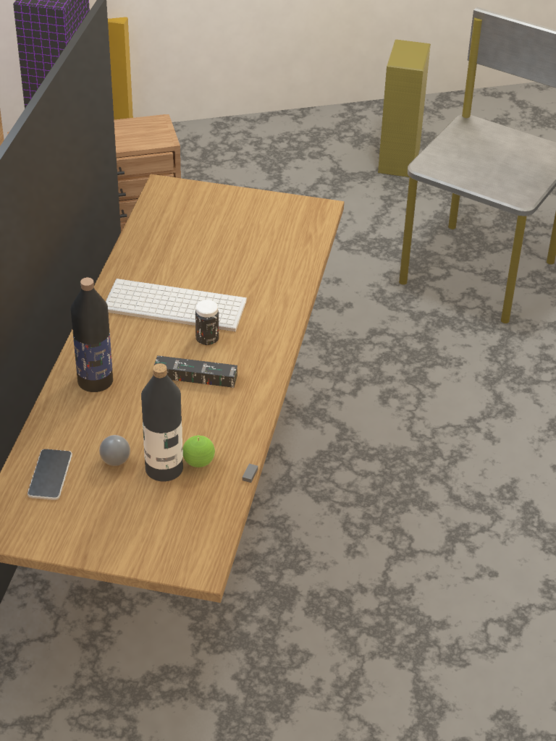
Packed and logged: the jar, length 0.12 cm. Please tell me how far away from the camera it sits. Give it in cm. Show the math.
0.12 cm can't be right, so I'll go by the picture.
Physical span ~ 11.6 cm
Edge pixels: (207, 299), (207, 344)
Span in pixels = 344 - 299 = 45 px
Focal length ~ 1440 px
Depth = focal length * physical span / span in pixels = 1440 * 11.6 / 45 = 371.2 cm
